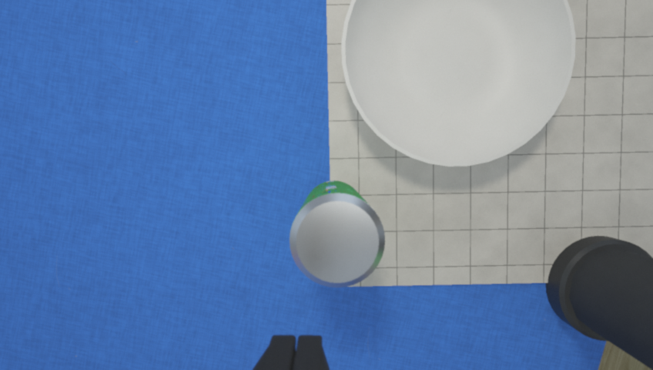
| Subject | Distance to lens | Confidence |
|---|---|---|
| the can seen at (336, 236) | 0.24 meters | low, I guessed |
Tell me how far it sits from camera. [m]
0.2
